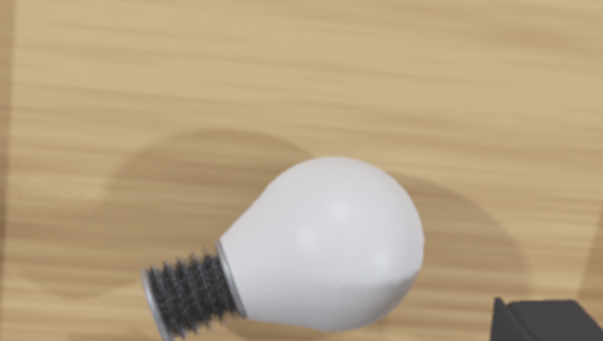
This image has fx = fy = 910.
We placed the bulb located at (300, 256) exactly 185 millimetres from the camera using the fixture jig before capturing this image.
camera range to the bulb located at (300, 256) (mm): 185
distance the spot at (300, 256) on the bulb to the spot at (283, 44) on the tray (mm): 51
